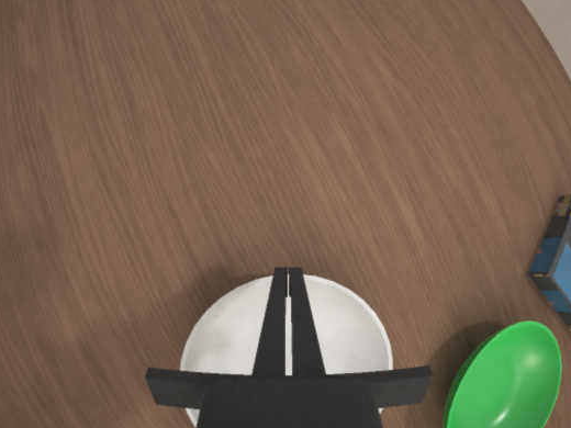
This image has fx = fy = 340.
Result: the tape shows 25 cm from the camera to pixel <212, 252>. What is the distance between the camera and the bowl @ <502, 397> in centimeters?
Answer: 26.9 cm
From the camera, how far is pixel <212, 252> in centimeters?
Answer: 25 cm
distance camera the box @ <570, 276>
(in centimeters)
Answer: 27.1 cm
